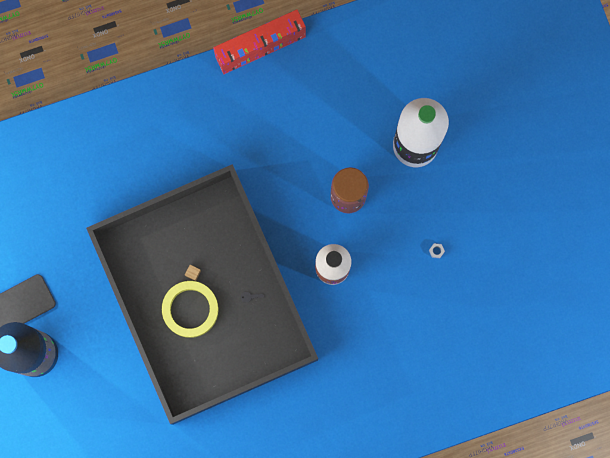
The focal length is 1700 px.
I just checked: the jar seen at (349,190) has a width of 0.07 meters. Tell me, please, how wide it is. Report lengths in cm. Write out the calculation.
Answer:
Real size = 7.0 cm (your figure)
Answer: 7.0 cm
